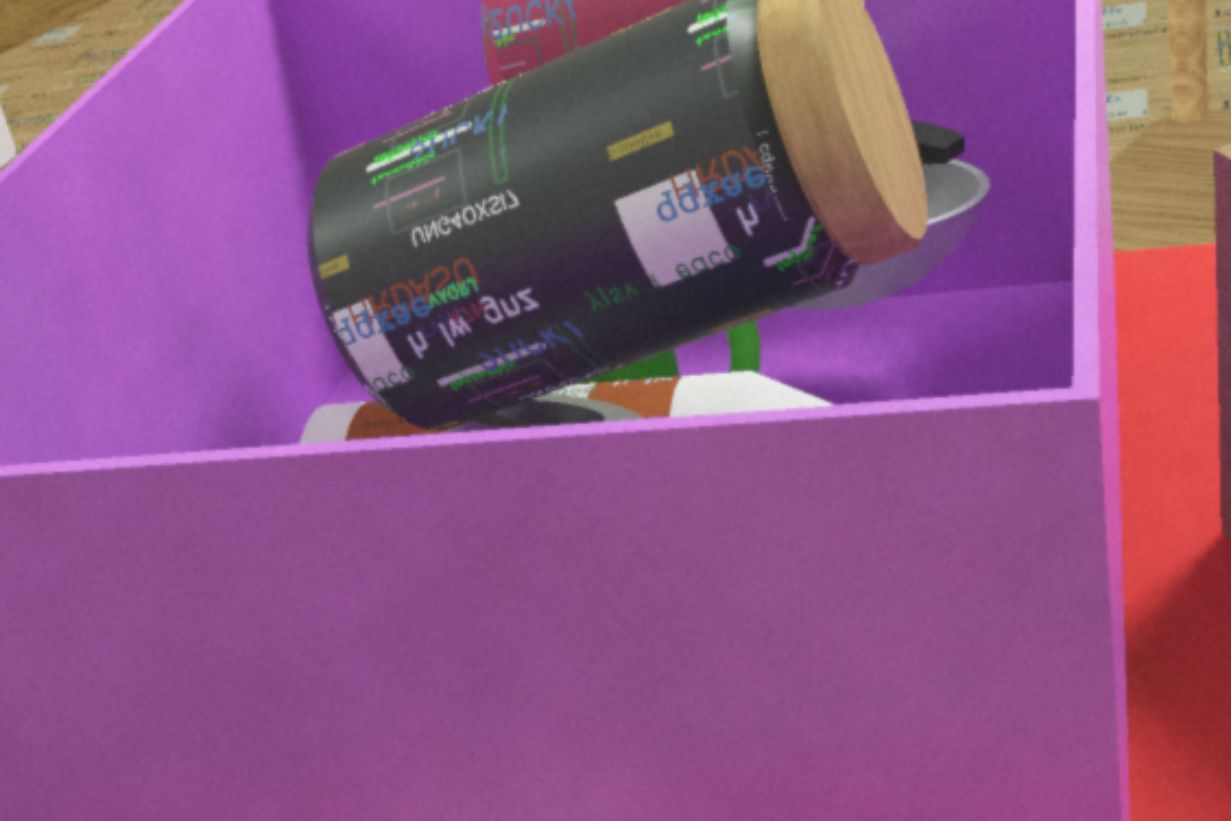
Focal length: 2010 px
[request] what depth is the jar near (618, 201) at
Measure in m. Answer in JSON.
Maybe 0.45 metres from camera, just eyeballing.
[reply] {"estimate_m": 0.458}
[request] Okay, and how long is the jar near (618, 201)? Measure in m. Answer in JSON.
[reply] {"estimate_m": 0.149}
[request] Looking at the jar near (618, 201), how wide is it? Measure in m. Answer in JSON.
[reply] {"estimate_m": 0.074}
